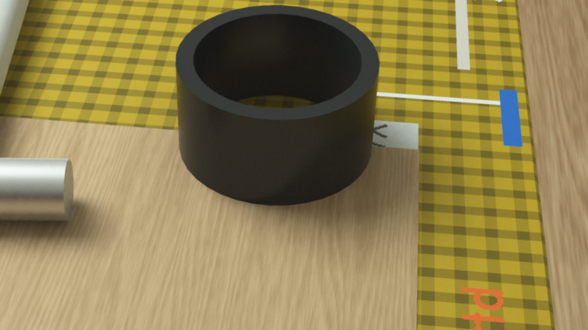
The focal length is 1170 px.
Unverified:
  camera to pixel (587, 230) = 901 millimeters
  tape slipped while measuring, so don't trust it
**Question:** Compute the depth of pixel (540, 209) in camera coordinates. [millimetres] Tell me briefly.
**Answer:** About 529 millimeters from the camera.

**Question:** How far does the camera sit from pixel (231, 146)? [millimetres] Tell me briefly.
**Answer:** About 506 millimeters.

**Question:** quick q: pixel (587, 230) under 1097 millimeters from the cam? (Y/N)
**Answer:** N

